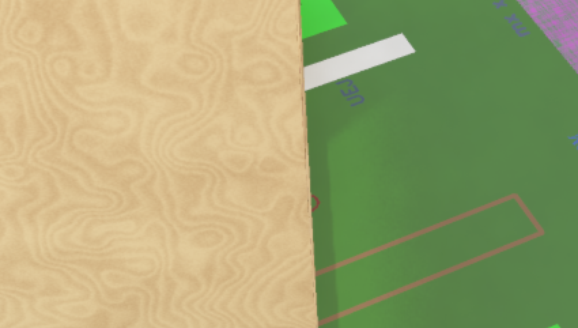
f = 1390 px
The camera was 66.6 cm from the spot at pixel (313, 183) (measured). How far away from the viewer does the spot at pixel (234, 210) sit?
Roughly 31.5 cm.

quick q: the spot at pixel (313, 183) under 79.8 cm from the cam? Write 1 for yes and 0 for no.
1

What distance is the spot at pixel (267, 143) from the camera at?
Roughly 29.9 cm.

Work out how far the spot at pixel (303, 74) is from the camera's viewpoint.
Roughly 70.1 cm.

